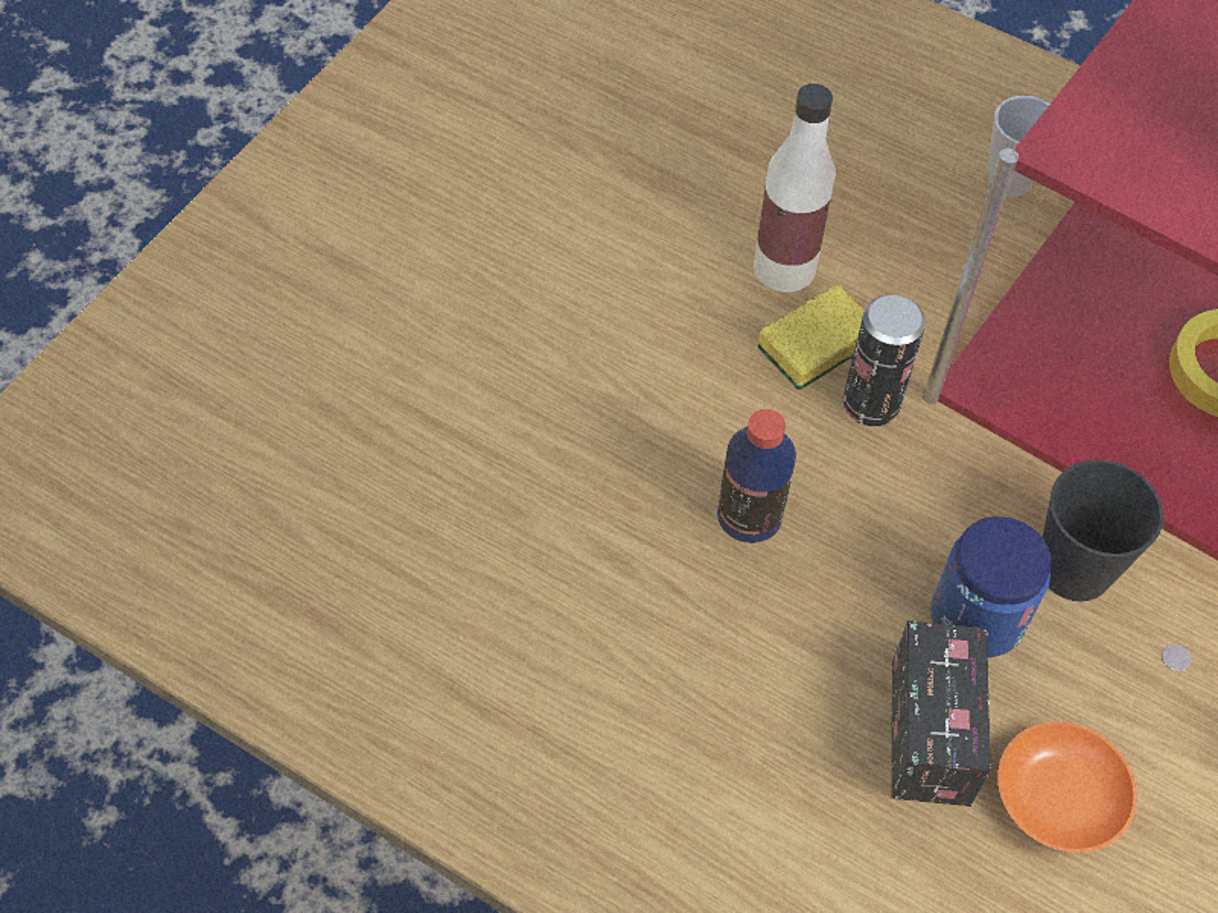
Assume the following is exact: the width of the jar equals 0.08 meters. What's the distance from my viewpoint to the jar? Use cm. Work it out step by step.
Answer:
Physical size ≈ 8.0 cm (as stated)
Endpoints: (948, 560), (1037, 605)
Size in the image = √((1037 - 948)² + (605 - 560)²) = 100 px
Focal length ≈ 1750 px
Depth = focal length × physical size / size in the image = 1750 × 8.0 / 100 = 140.0 cm
